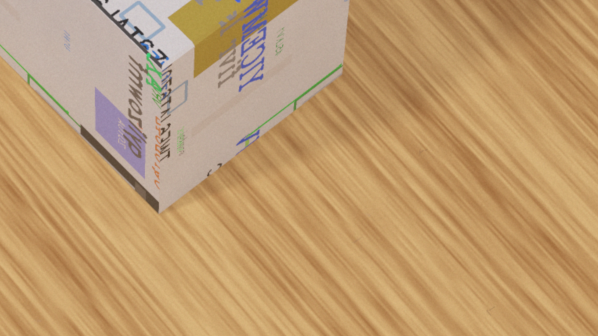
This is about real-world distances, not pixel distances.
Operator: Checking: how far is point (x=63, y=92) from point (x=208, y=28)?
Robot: About 2.7 inches apart.
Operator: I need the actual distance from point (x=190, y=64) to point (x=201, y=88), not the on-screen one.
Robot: Looks like 0.6 inches.
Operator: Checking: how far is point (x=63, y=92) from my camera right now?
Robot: 36.7 inches.
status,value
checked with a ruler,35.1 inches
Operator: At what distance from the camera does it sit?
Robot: No need to estimate: it's 35.1 inches.
